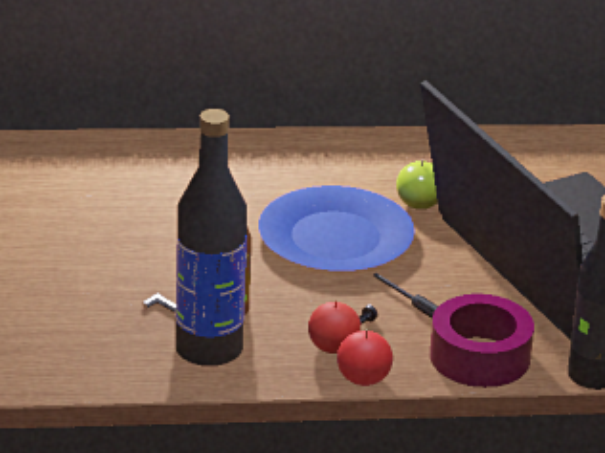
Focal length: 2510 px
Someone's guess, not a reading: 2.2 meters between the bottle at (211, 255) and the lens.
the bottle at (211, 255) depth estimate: 2.72 meters
